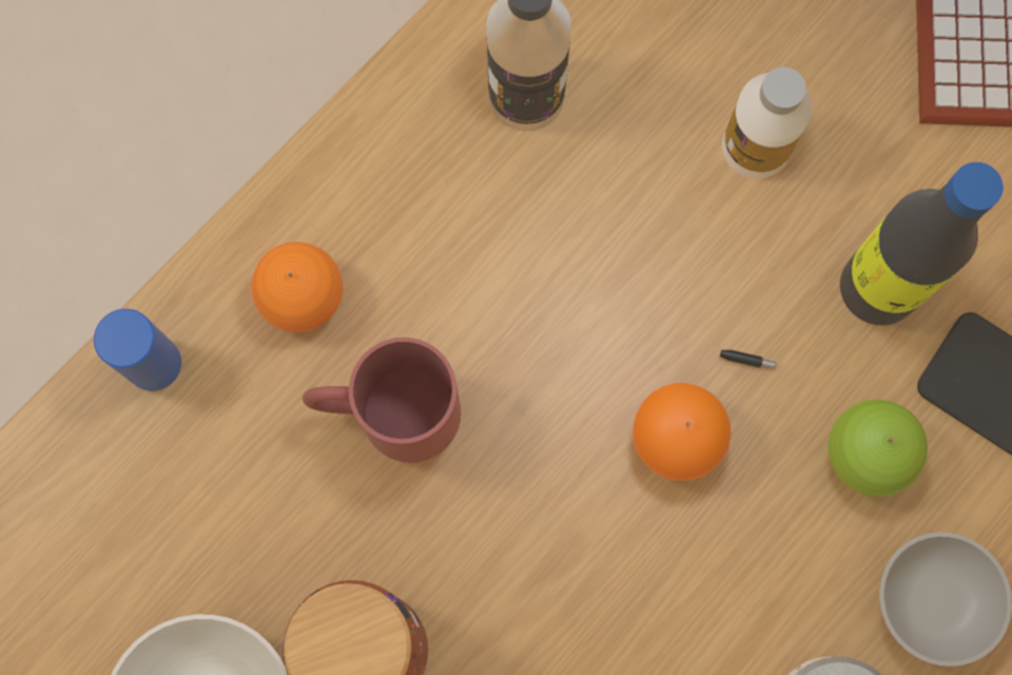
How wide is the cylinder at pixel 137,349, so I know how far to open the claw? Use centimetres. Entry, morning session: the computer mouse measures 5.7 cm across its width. Approx. 3.9 cm
